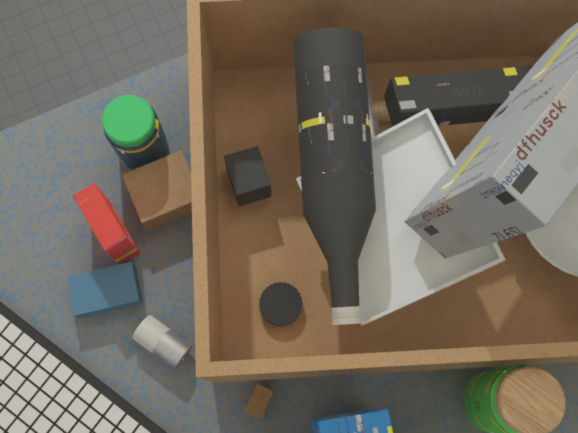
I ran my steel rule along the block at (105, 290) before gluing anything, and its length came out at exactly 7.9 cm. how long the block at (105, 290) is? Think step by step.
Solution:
Actual span: about 7.9 cm, as given
There's nothing to calculate: the length is 7.9 cm.
